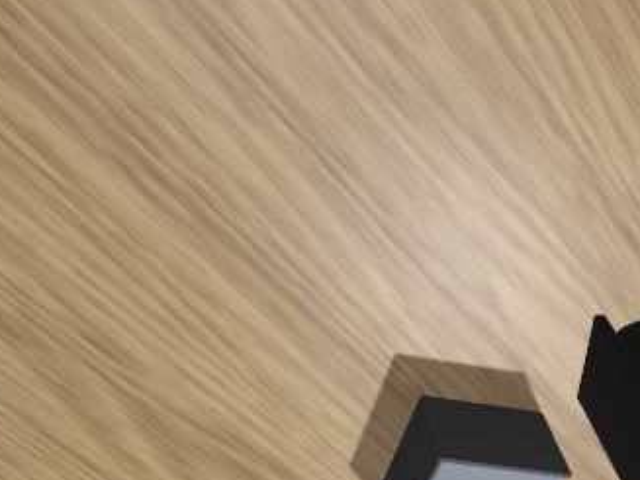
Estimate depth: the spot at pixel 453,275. 7.1 inches
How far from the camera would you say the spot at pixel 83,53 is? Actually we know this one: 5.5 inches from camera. 5.5 inches
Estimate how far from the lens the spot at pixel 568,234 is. 6.9 inches
